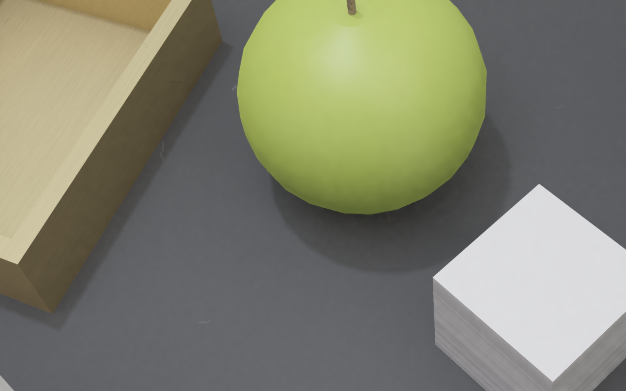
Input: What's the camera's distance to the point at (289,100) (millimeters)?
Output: Close to 306 mm.
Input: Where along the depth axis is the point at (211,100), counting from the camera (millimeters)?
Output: That's 390 mm.
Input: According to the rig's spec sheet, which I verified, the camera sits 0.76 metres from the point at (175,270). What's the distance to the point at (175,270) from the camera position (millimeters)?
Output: Depth: 760 mm.
